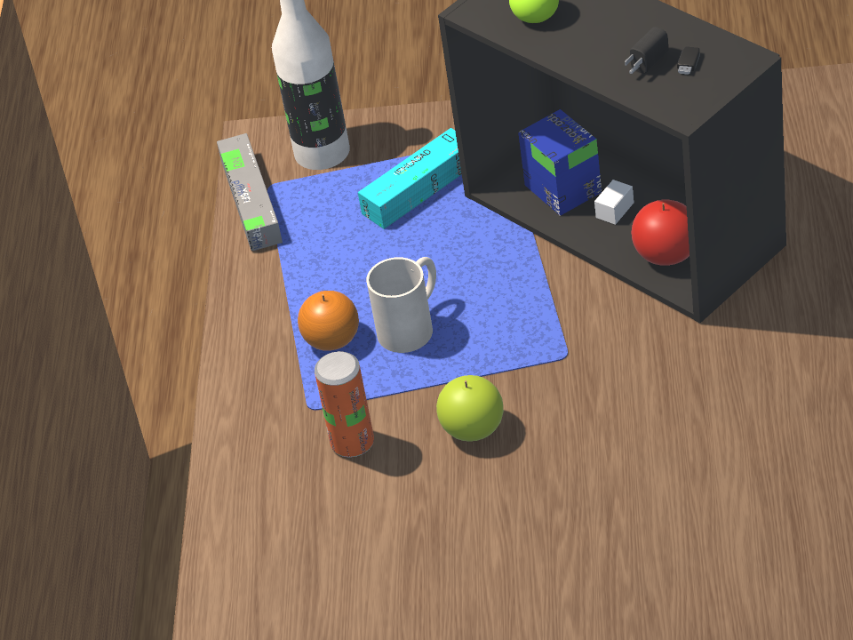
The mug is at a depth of 3.01m.
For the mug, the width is 0.07m.
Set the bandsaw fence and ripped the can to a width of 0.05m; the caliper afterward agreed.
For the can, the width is 0.05m.
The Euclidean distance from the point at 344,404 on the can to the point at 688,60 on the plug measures 0.55m.
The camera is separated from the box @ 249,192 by 3.16m.
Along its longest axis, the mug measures 0.11m.
